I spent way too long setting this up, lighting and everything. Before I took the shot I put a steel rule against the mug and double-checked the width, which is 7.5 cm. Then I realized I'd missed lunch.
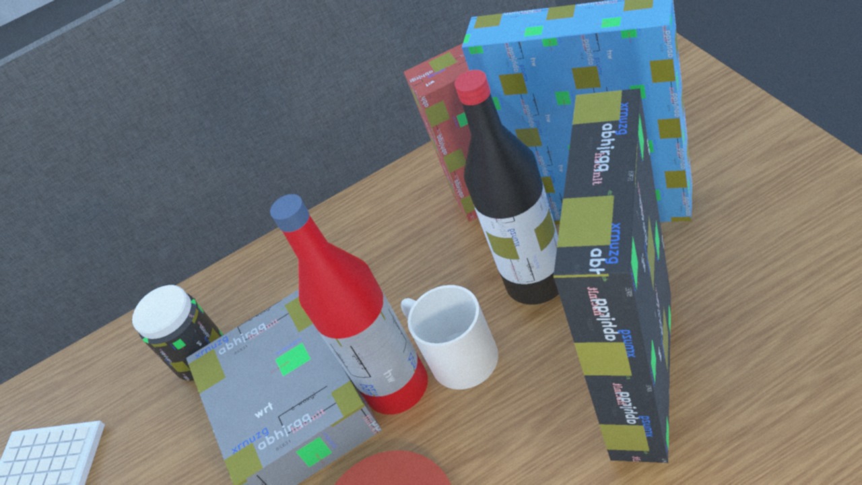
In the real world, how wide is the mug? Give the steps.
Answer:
Real span ≈ 7.5 cm, as given
No estimate is needed, so the answer is 7.5 cm.
